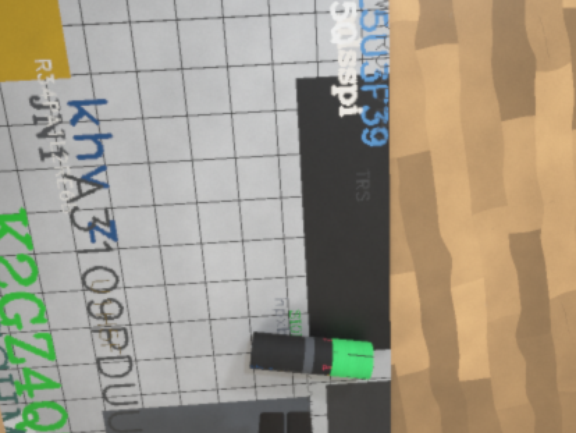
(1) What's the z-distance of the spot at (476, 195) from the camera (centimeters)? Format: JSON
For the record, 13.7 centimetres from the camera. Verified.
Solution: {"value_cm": 13.7}
